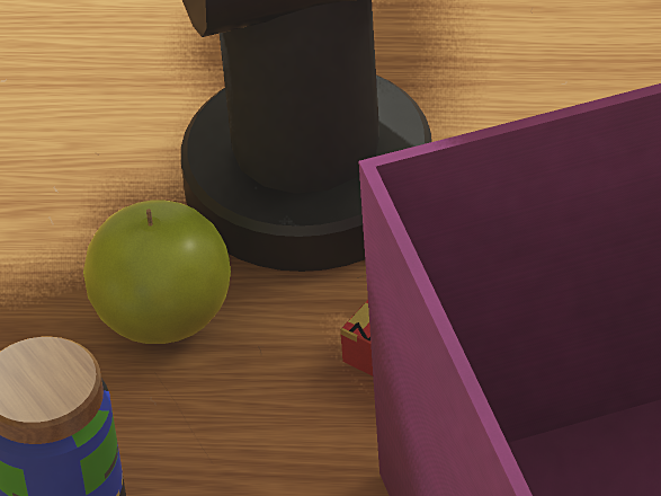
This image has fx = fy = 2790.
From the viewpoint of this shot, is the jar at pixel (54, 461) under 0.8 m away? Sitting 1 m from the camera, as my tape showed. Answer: No.
